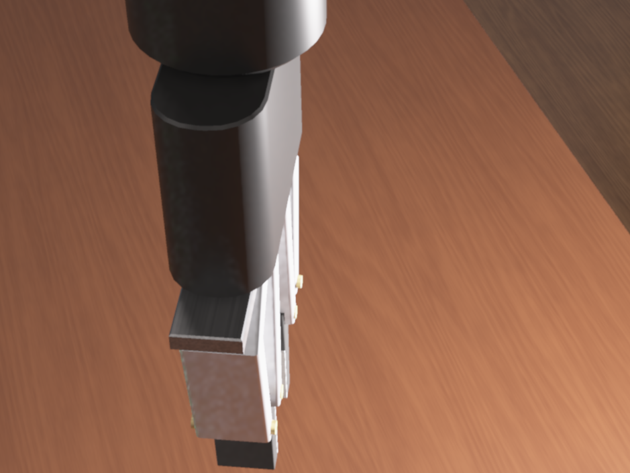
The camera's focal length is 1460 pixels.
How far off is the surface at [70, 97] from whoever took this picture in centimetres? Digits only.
127.2
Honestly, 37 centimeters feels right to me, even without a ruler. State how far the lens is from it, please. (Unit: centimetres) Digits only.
127.2
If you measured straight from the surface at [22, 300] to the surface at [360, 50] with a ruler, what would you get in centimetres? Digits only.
41
